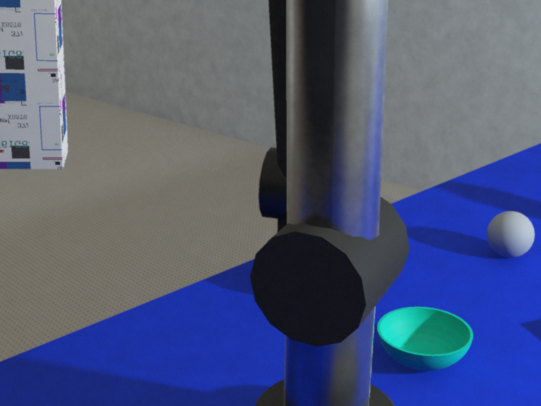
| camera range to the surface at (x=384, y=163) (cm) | 390.5 |
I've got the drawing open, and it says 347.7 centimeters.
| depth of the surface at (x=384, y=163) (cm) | 347.7 |
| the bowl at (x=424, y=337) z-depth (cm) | 95.1 |
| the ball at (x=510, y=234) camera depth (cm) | 110.9 |
